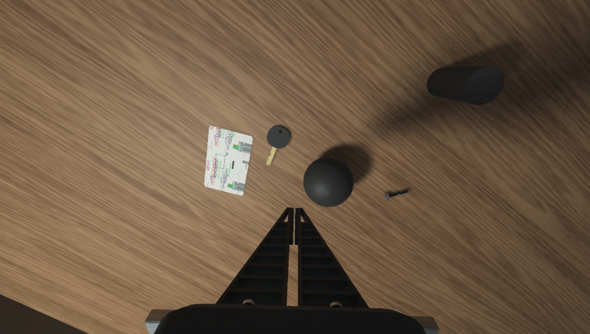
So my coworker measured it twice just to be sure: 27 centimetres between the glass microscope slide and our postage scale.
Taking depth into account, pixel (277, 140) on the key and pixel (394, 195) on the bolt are 16 centimetres apart.
